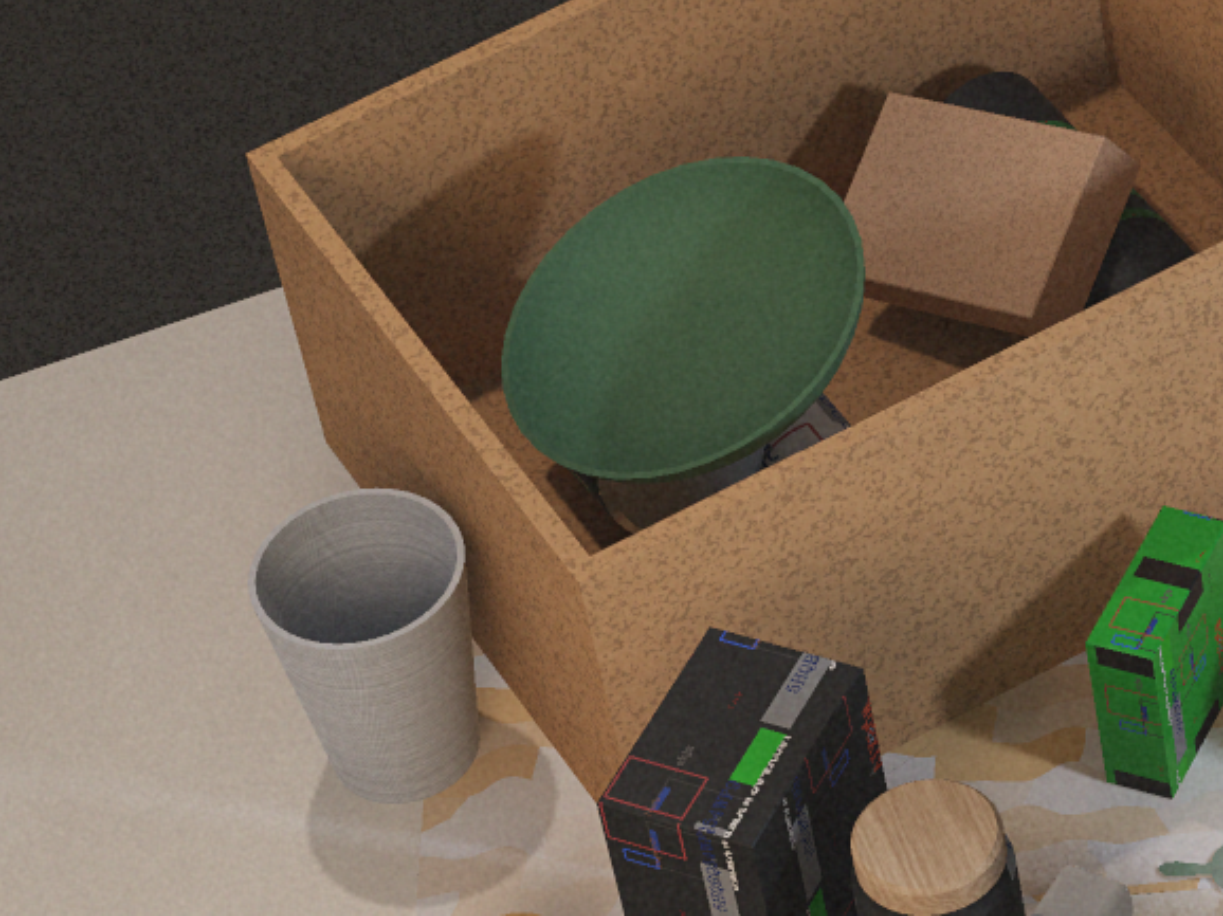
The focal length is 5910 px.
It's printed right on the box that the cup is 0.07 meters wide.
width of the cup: 0.07 meters
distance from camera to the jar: 1.93 meters
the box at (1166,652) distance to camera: 2.08 meters
